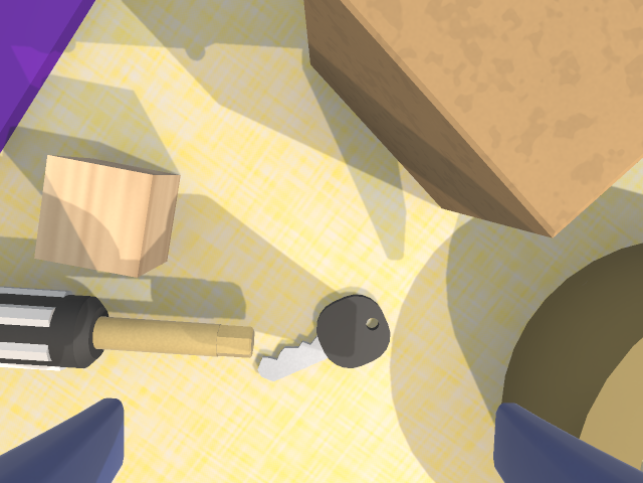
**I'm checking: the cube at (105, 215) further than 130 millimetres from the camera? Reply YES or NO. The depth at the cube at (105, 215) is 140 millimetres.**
YES

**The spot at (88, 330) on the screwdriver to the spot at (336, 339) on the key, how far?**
73 millimetres

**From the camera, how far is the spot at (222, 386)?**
174 millimetres

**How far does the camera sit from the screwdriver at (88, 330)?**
153 millimetres

